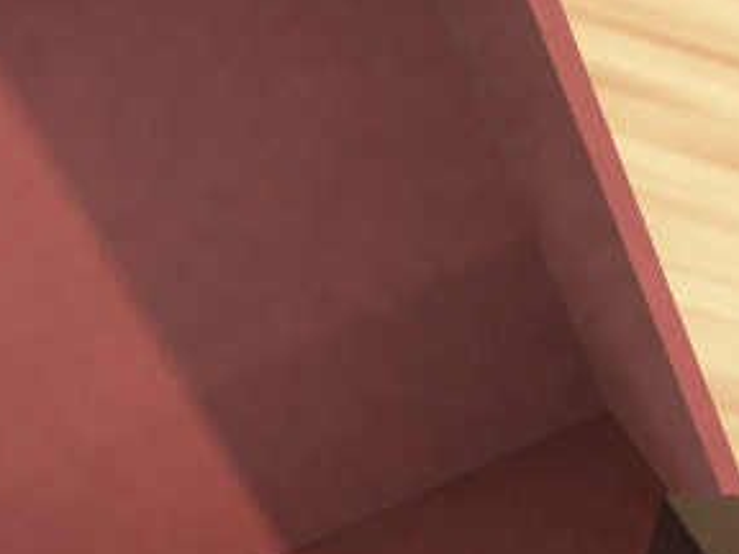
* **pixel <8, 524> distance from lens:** 24.6 cm.
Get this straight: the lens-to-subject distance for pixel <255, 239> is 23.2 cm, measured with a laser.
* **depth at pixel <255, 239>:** 23.2 cm.
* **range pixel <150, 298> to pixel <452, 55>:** 6.9 cm.
